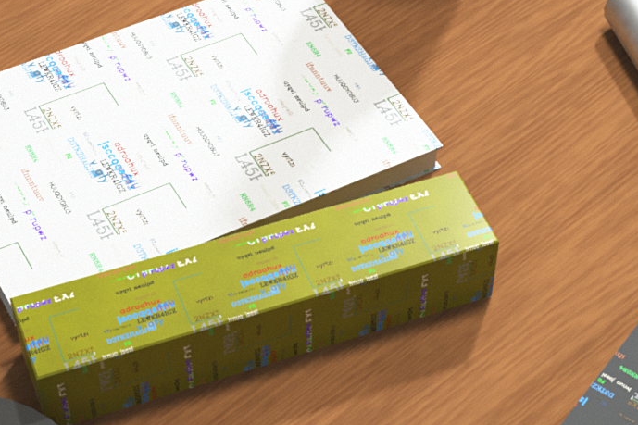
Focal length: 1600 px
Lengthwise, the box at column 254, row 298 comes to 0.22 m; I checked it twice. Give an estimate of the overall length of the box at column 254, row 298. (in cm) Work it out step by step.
True size ≈ 22.0 cm (as stated)
So the length is 22.0 cm.
